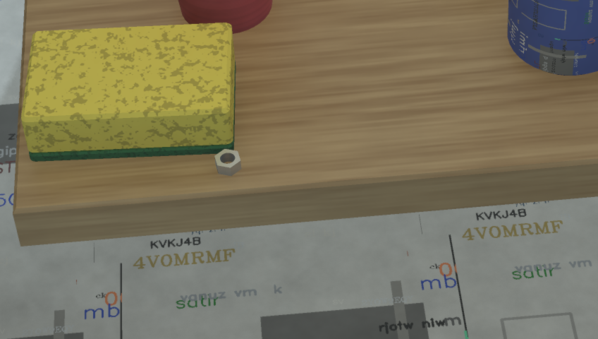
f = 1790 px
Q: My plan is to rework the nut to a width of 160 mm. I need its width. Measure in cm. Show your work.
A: Depth: about 95.8 cm
Edges: (215, 165), (239, 159)
Apparent span = sqrt((239 - 215)^2 + (165 - 159)^2) = 25 px
Physical span = depth * apparent span / focal length = 95.8 * 25 / 1790 = 1.3 cm
